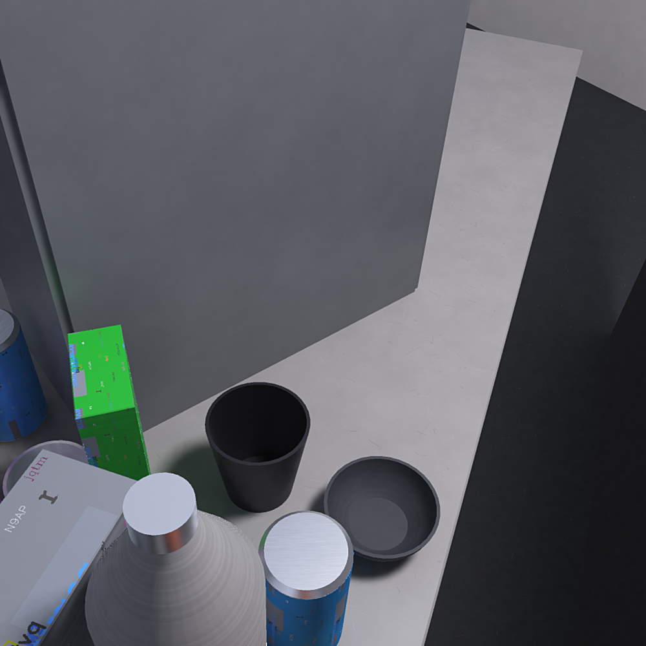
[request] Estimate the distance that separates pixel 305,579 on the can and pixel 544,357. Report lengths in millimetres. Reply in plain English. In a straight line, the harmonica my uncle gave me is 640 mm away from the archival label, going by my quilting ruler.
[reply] I'd say 1422 mm.
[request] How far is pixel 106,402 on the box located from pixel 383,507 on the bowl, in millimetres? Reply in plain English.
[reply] They're about 279 mm apart.
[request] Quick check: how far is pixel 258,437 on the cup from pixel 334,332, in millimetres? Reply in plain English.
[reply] About 188 mm, straight-line.
